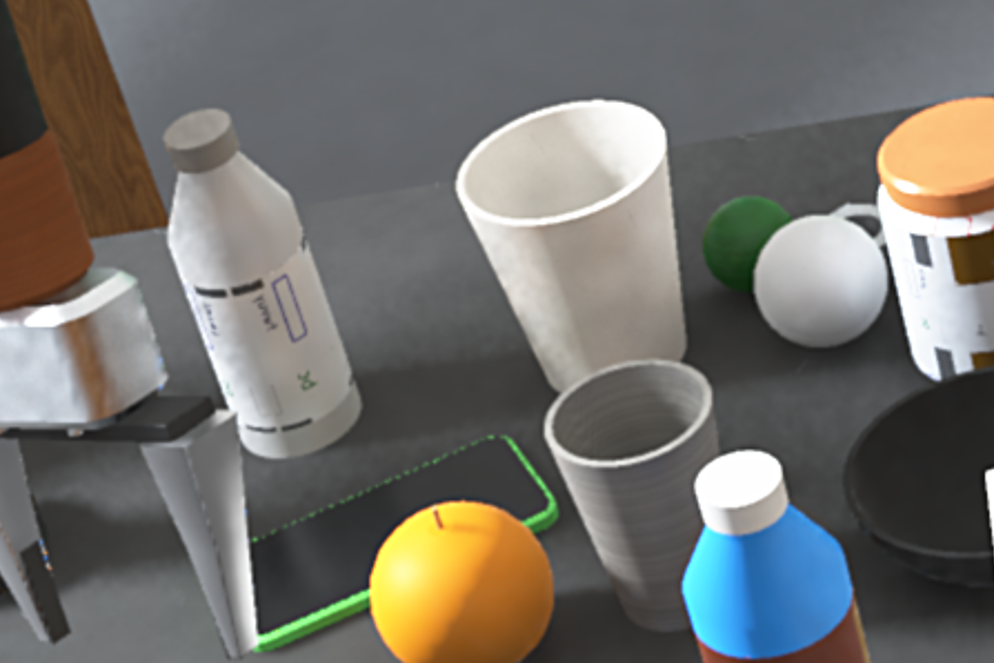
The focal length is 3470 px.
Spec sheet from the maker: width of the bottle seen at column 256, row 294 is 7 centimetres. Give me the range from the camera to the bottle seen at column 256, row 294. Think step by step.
Real size ≈ 7.0 cm (your figure)
Edge pixels: (192, 303), (311, 261)
Size in pixels = √((311 − 192)² + (303 − 261)²) = 126 px
Distance from the camera = focal length × real size ÷ size in pixels = 3470 × 7.0 ÷ 126 = 192.8 cm
